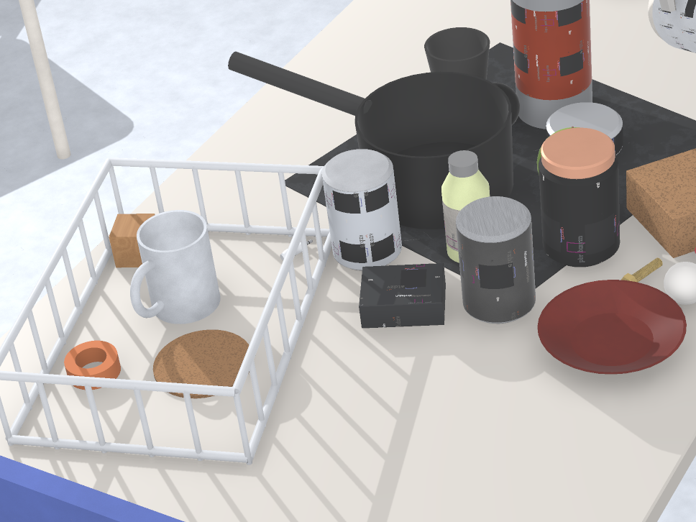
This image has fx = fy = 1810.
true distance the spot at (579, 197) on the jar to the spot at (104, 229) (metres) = 0.52
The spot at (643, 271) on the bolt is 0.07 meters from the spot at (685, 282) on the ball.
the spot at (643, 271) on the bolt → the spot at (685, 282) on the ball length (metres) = 0.07
